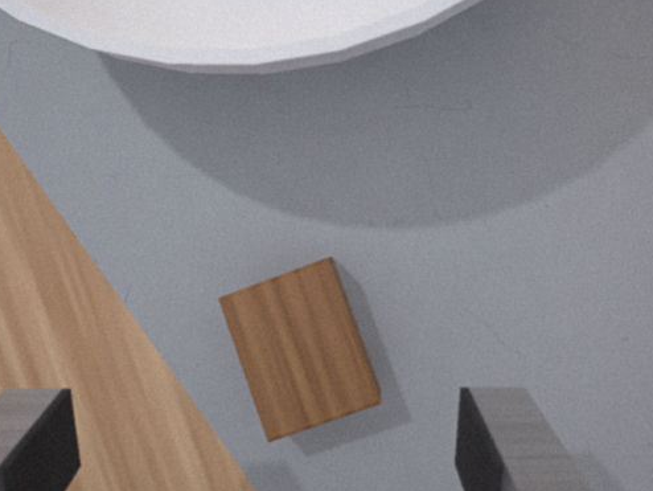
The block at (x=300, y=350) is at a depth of 14 cm.
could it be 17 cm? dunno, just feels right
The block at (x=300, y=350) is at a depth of 14 cm.
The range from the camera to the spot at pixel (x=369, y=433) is 15 cm.
